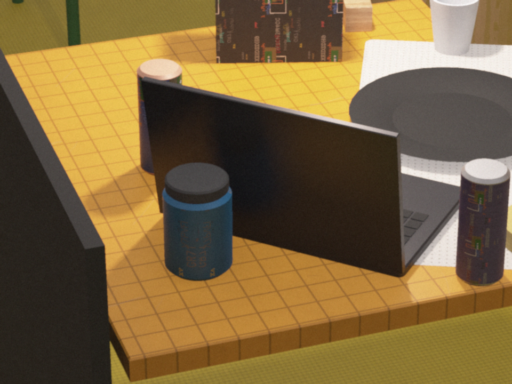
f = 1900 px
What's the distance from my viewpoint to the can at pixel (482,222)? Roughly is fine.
202 cm.
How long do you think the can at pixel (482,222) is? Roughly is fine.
14 cm.
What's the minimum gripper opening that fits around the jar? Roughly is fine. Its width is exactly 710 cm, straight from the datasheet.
Roughly 7 cm. The 710 cm figure must have the wrong number or unit.
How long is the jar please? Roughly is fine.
13 cm.
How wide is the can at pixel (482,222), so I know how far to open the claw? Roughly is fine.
5 cm.
